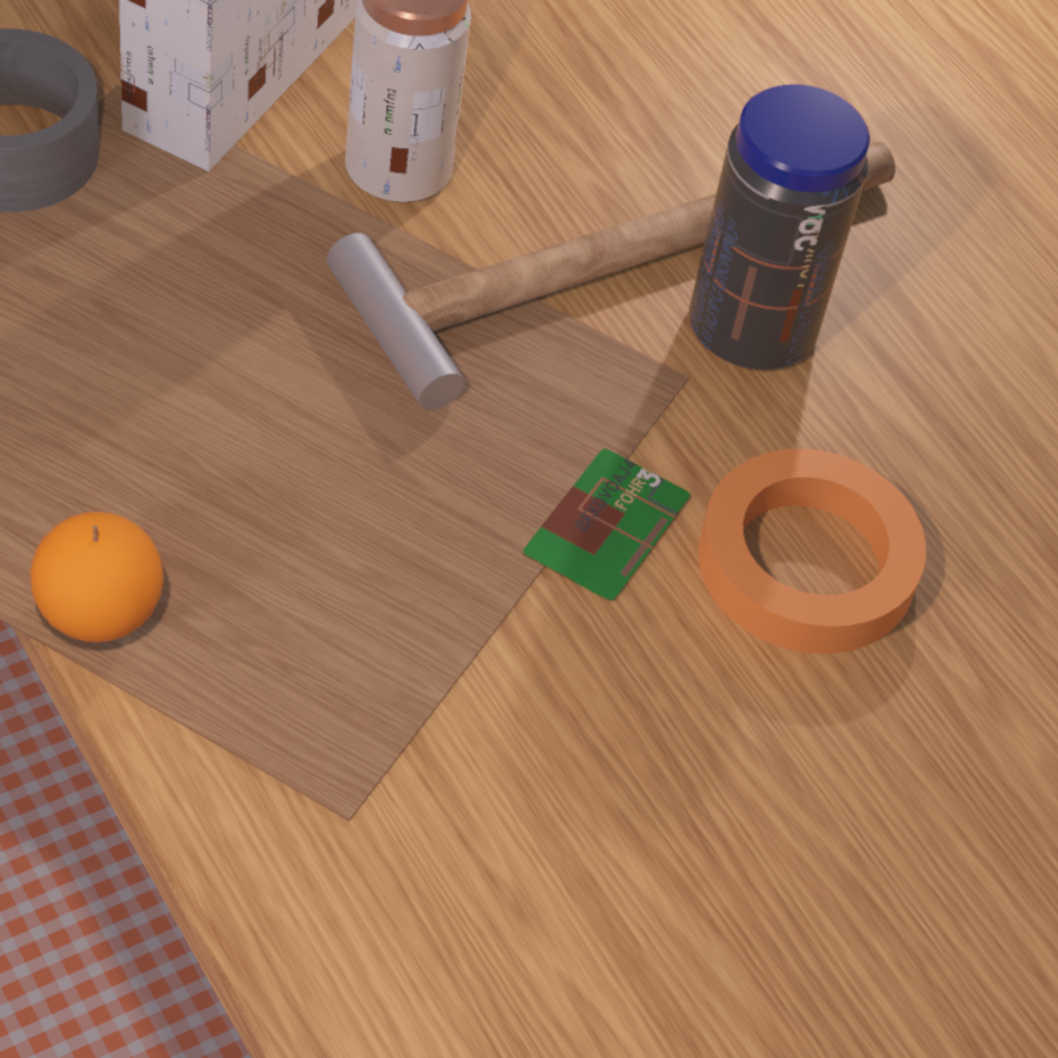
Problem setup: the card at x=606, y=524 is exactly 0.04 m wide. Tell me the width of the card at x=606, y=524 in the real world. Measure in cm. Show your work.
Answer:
Actual span = 4.0 cm (as stated)
There's nothing to calculate: the width is 4.0 cm.
